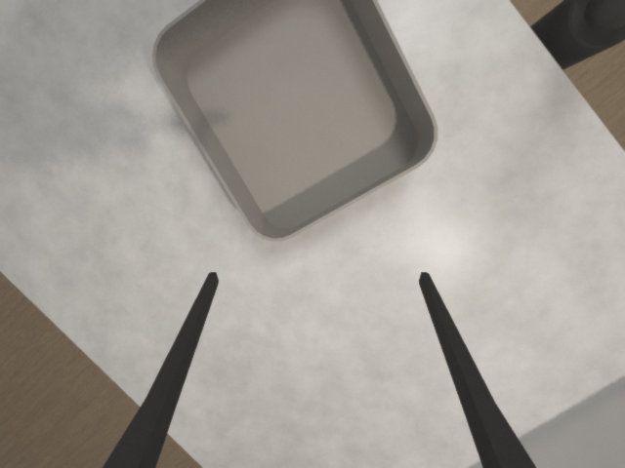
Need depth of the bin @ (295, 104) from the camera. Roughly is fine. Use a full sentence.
The range from the camera to the bin @ (295, 104) is 46 cm.
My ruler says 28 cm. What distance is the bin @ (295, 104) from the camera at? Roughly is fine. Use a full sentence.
Seen from the camera, the bin @ (295, 104) lies at a depth of 28 cm.
